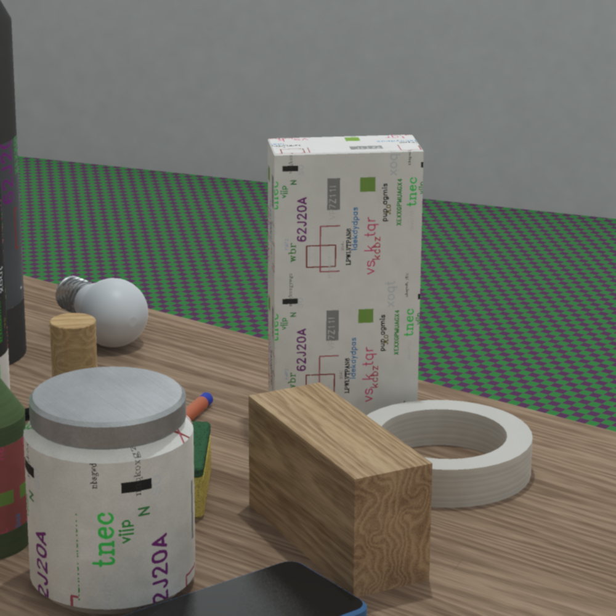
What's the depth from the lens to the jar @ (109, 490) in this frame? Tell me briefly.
The camera depth at the jar @ (109, 490) is 1 m.
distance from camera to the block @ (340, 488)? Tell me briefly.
The block @ (340, 488) is at a depth of 1.042 m.
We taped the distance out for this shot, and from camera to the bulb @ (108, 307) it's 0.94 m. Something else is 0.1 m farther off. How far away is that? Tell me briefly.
It works out to 1.04 m.
